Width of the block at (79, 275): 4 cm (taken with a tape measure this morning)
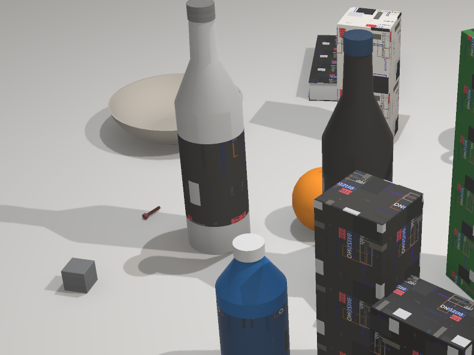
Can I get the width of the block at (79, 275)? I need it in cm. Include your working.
Actual size = 4.0 cm (as stated)
So the width is 4.0 cm.
